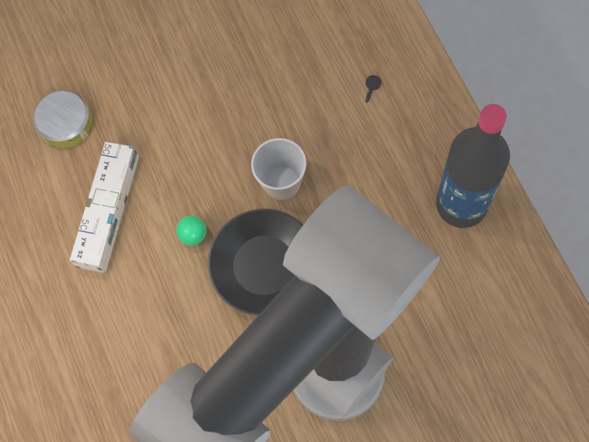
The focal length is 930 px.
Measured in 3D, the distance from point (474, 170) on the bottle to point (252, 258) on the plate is 36 cm.
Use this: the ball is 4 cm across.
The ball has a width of 4 cm.
